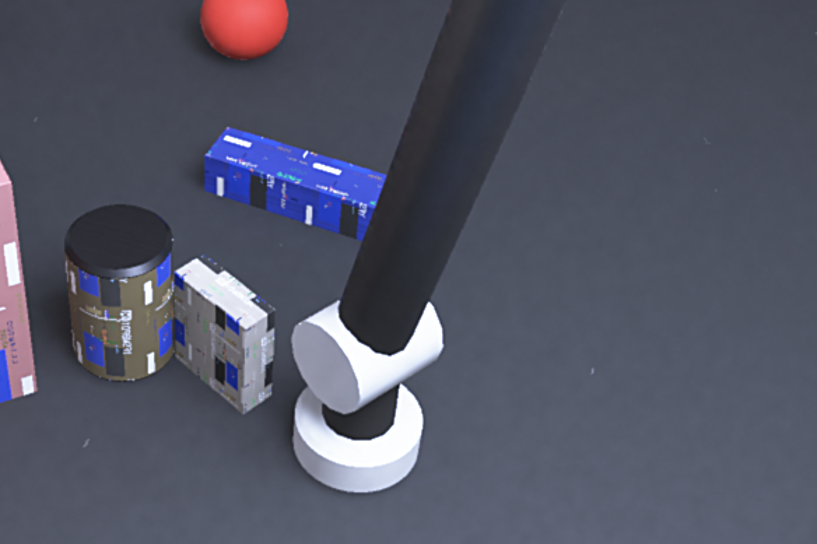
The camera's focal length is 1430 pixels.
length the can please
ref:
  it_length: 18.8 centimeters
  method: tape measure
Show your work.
True size ~ 18.8 cm, as given
No estimate is needed, so the answer is 18.8 cm.
